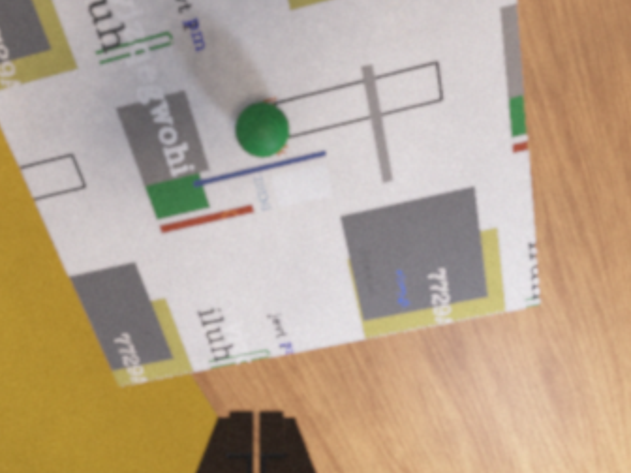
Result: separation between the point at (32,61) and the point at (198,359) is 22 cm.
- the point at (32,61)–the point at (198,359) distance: 22 cm
